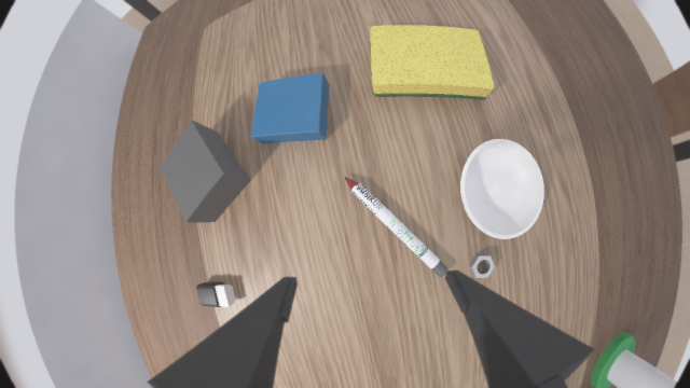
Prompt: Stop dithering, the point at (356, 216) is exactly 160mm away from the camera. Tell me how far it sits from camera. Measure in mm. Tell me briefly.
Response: 160mm.

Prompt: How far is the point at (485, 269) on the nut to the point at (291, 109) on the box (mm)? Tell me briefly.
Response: I get 174mm.

